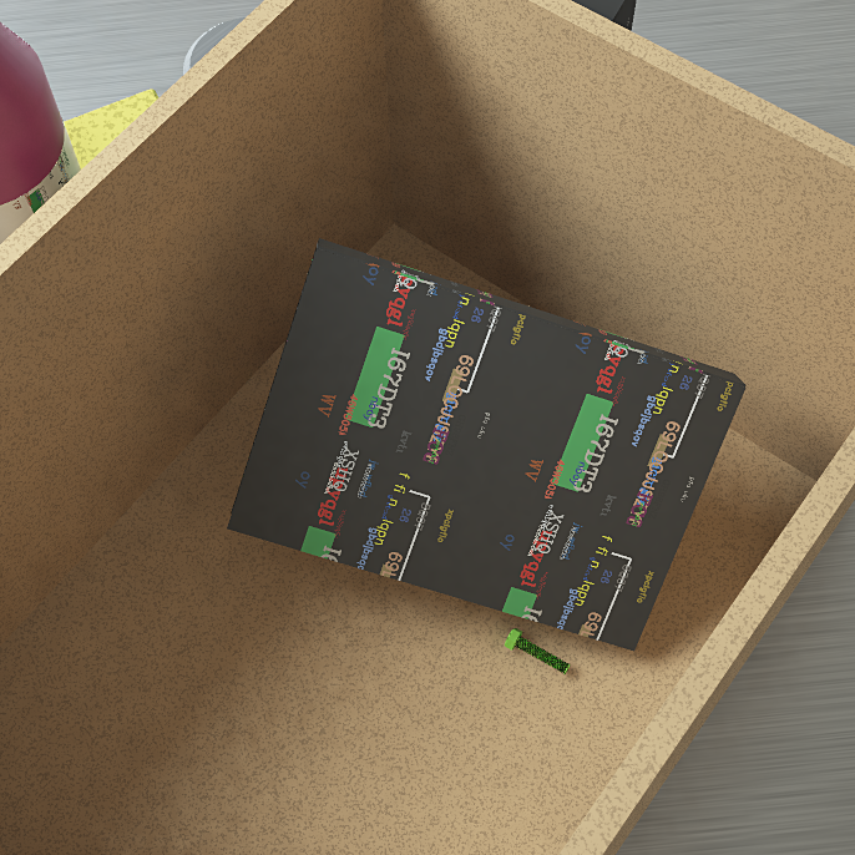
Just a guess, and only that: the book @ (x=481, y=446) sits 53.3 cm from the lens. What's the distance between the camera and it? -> 60.3 cm.
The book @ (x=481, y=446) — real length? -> 19.8 cm.
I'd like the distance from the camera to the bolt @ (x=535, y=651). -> 64.3 cm.
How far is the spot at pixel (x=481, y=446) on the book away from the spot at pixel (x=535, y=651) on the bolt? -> 10.9 cm.
